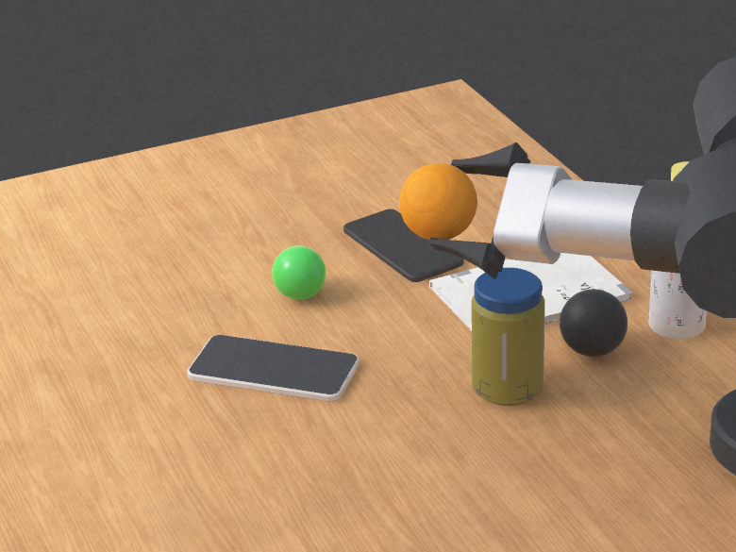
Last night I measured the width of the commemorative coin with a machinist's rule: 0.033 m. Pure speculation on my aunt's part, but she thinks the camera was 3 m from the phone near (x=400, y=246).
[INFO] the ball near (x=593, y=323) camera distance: 1.7 m.
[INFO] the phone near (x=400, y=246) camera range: 1.9 m.
